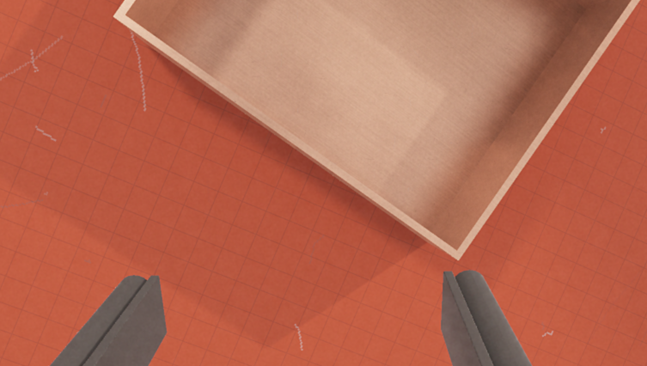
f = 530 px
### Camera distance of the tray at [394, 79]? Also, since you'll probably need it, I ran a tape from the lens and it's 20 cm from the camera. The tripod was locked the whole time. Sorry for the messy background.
20 cm

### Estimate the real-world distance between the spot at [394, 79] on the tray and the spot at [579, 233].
9.9 cm

